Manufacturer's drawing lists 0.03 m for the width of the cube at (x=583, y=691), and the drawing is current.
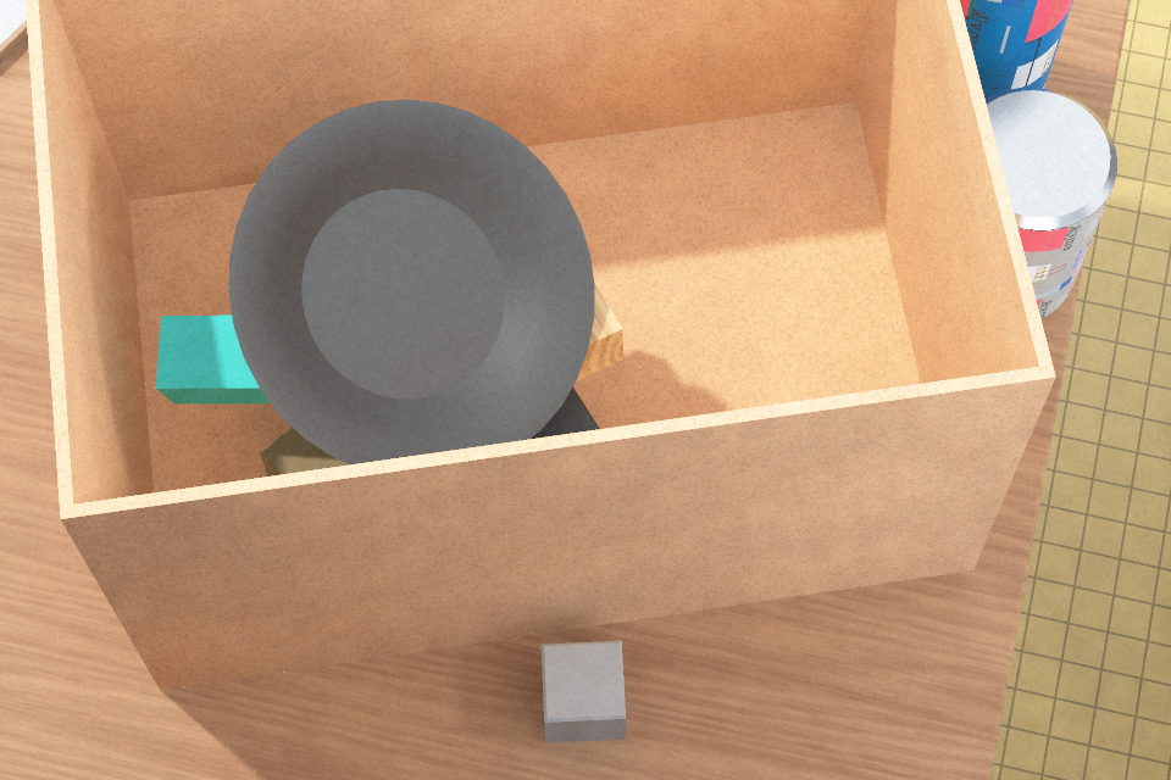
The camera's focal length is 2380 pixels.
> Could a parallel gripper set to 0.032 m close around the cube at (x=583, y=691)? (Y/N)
Y
